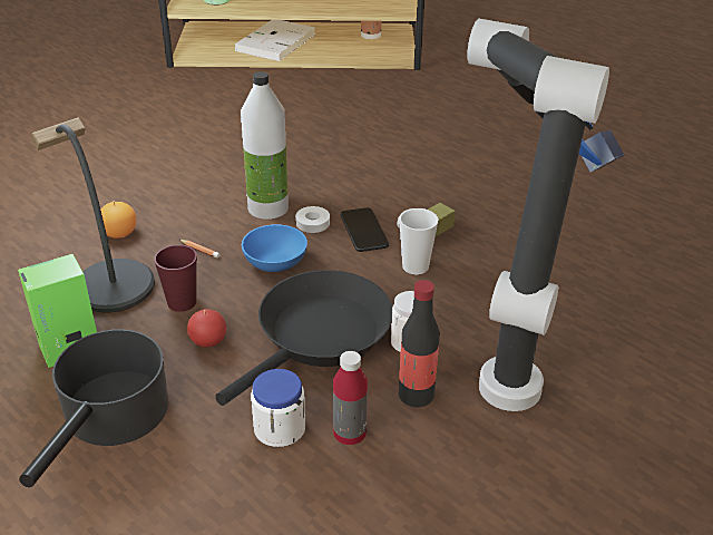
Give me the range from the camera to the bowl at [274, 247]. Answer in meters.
1.79m, roughly.
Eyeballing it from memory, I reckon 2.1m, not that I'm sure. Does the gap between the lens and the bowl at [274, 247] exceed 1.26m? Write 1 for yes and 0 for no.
1
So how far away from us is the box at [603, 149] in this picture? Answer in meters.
Close to 1.69m.
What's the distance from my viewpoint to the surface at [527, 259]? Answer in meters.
Estimated at 1.32m.
